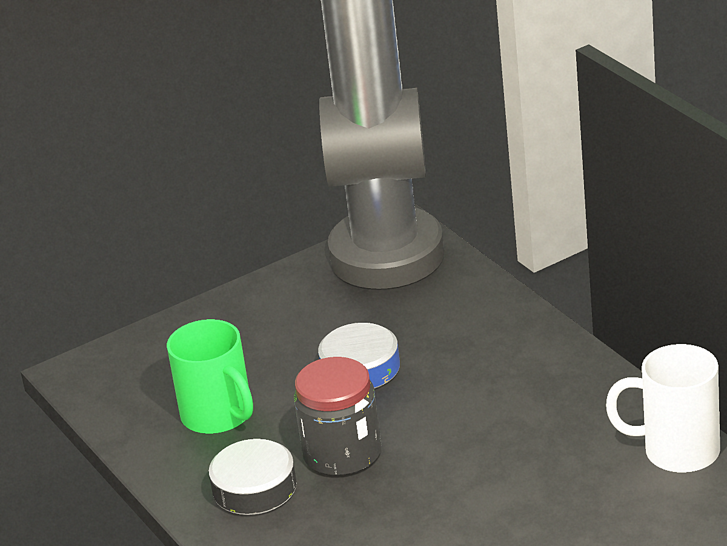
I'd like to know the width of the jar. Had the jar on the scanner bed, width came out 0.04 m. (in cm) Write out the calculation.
Actual size = 4.0 cm (given)
There's nothing to calculate: the width is 4.0 cm.
